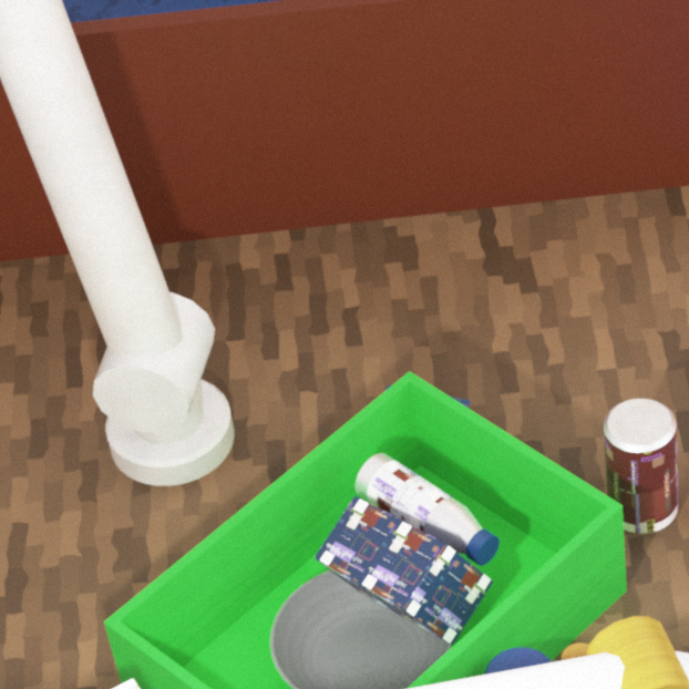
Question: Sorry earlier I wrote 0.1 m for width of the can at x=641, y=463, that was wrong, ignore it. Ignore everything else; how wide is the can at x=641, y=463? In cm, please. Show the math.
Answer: Distance ≈ 246.0 cm
Endpoints: (606, 467), (675, 465)
Size in pixels = √((675 − 606)² + (467 − 465)²) = 69 px
Focal length ≈ 2700 px
Physical size = distance × size in pixels ÷ focal length = 246.0 × 69 ÷ 2700 = 6.3 cm
